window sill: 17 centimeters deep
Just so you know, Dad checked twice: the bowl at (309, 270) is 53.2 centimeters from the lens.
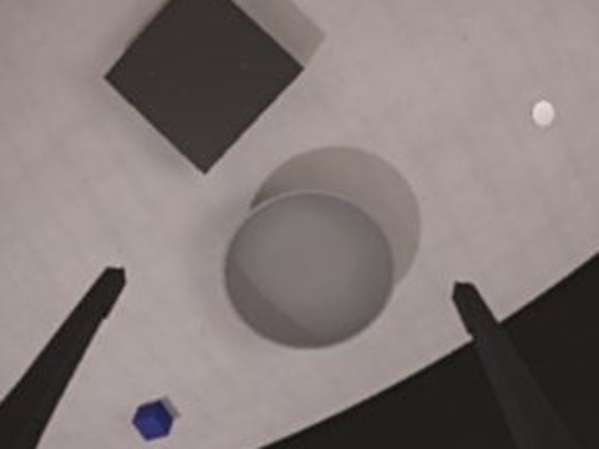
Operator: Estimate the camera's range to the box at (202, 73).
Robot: 43.3 centimeters.
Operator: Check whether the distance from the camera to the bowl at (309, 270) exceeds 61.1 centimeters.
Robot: No.
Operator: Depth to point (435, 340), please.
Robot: 56.9 centimeters.
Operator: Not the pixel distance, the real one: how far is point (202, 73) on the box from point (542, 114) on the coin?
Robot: 35.9 centimeters.
